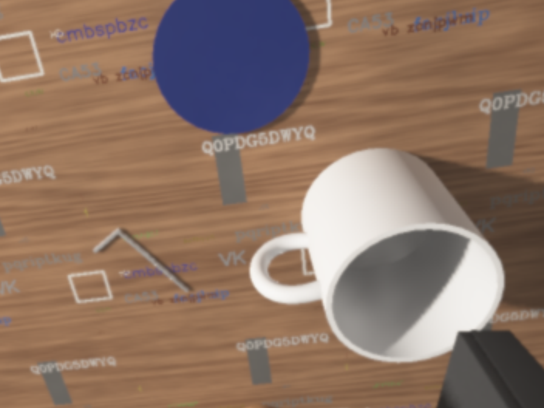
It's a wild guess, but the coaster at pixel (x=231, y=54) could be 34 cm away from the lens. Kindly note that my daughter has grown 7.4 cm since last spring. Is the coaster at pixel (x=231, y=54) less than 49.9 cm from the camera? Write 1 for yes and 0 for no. 1
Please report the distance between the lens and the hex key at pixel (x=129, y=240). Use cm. 37.3 cm
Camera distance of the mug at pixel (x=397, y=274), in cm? 38.8 cm
